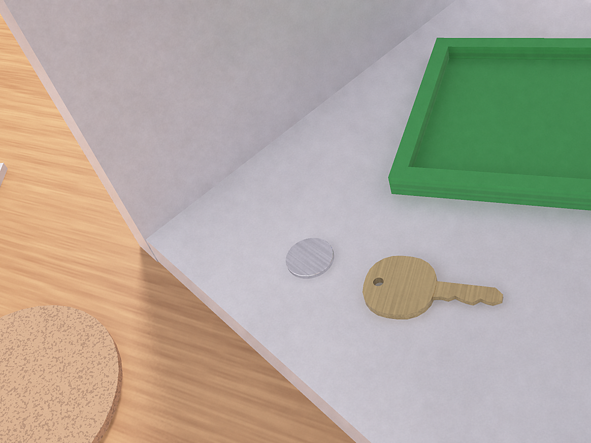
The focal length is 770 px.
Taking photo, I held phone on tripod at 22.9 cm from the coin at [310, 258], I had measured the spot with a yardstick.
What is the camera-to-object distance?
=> No need to estimate: it's 22.9 cm.
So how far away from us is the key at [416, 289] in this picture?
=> The depth is 21.1 cm.
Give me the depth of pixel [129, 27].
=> 21.3 cm from the camera.
